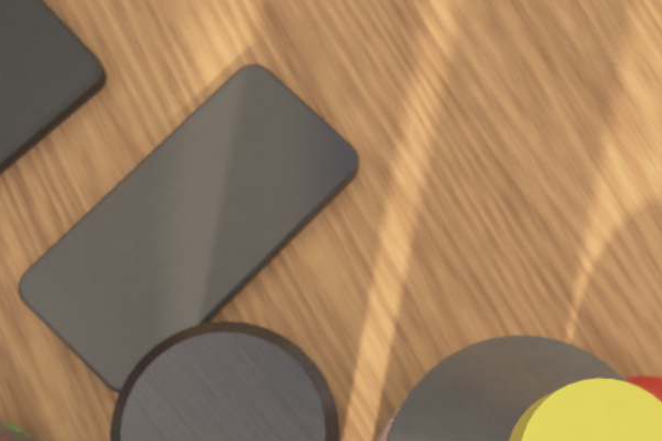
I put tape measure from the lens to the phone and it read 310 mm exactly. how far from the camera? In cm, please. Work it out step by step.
Depth ≈ 31.0 cm (as stated)
So the depth is 31.0 cm.
